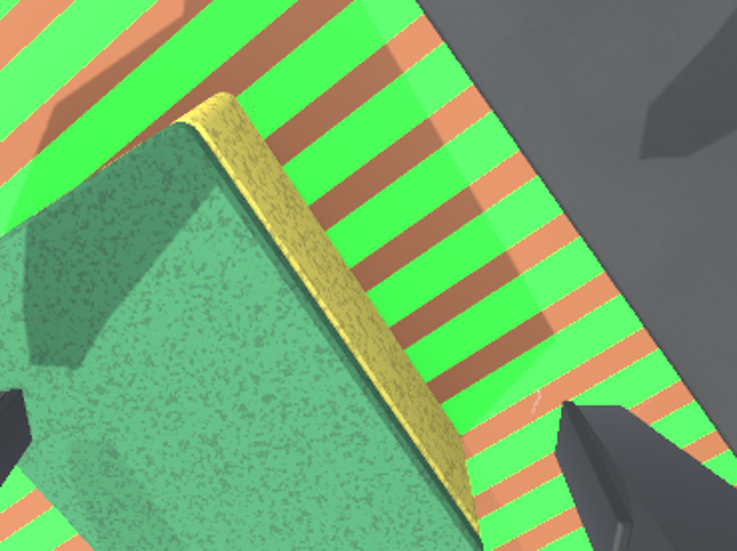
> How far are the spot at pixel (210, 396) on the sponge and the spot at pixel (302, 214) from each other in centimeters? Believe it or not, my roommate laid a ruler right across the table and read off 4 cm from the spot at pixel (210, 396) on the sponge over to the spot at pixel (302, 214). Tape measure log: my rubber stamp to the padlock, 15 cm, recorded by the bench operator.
The stated value is 4 cm.
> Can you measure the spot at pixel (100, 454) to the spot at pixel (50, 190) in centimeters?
Straight line: 5.8 cm.
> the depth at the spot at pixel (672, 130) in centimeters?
The camera is 13.8 cm from the spot at pixel (672, 130).
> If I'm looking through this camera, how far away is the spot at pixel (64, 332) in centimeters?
That's 11.1 cm.
